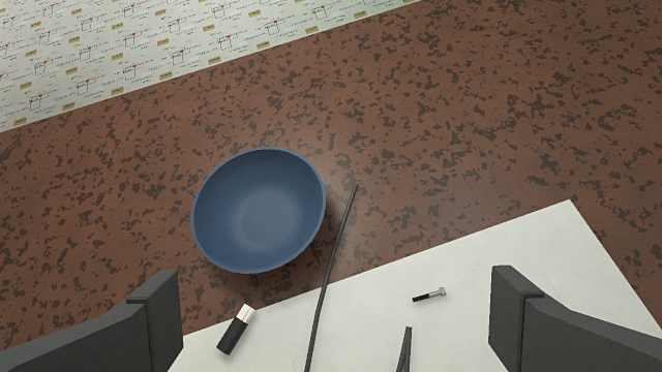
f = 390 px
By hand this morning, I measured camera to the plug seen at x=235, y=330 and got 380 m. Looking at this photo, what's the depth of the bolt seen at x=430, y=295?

Looks like 380 millimeters.

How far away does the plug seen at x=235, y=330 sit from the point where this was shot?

That 380 m doesn't fit this picture. I'd estimate 385 millimeters.

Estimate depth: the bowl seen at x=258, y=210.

Depth: 454 millimeters.

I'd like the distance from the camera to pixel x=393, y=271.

It's about 403 millimeters away.

